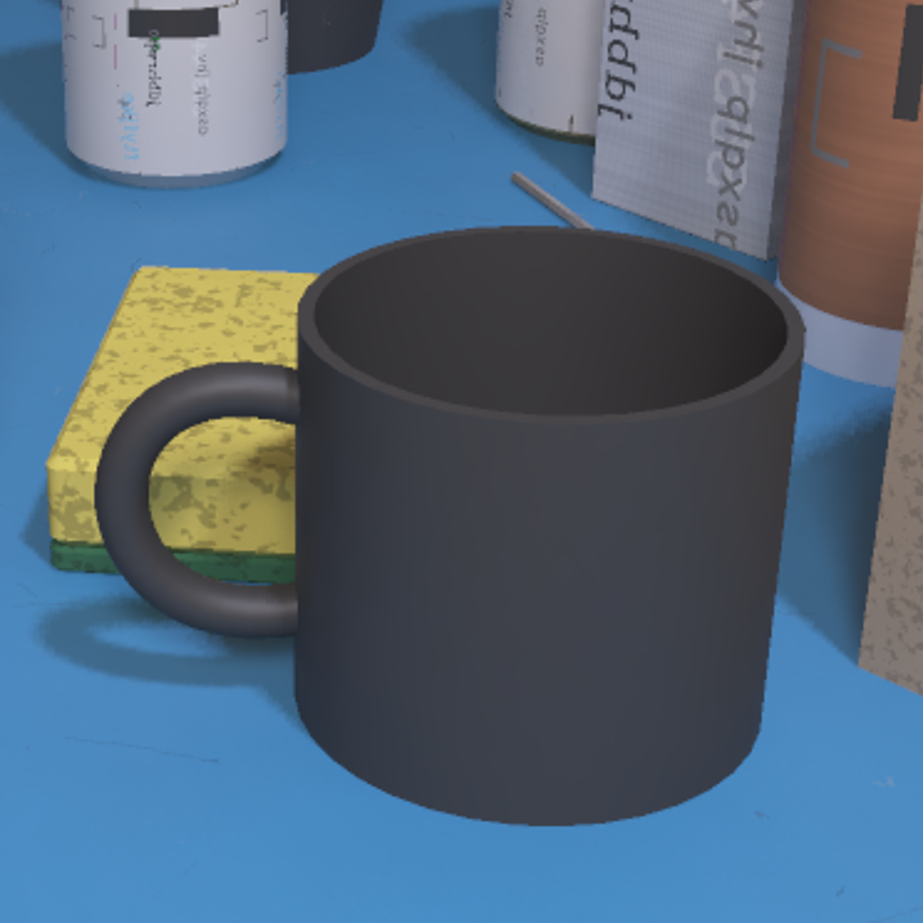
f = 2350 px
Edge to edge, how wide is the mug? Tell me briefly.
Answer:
About 4.8 inches across.
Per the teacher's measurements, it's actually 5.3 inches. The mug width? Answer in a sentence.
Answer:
That's given as 5.3 inches.
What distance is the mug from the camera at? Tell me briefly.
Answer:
16.9 inches.
